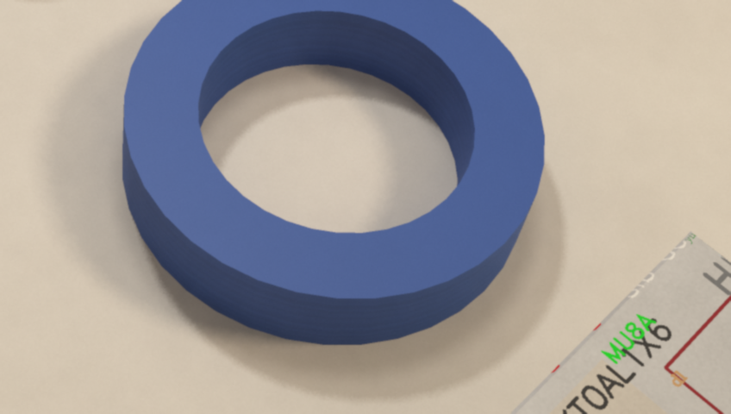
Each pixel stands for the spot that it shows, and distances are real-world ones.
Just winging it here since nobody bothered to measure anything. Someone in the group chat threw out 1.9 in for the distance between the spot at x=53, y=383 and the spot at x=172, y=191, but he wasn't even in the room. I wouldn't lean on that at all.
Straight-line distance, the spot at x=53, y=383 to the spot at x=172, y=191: 2.2 in.
